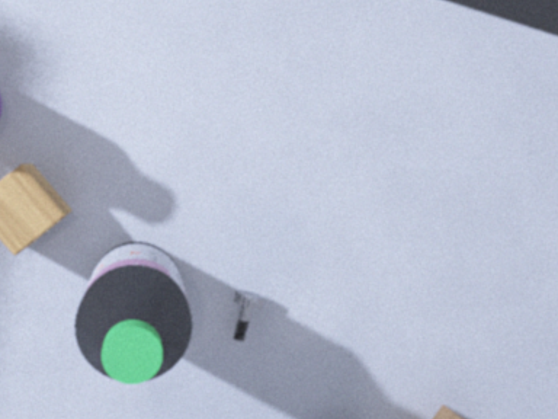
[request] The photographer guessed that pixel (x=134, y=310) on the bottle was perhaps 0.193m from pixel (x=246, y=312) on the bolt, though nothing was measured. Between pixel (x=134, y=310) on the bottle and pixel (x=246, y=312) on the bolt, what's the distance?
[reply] 0.164m
